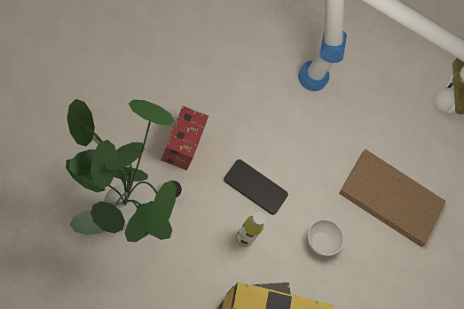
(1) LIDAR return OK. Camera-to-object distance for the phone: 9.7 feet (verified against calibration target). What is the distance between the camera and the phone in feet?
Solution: 9.7
